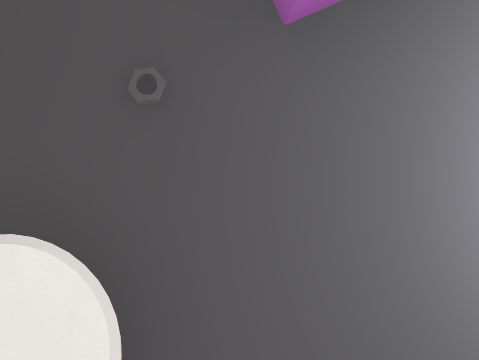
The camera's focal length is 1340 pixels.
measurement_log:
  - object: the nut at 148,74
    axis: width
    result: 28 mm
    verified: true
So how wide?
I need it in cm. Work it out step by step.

Actual size = 2.8 cm, as given
So the width is 2.8 cm.
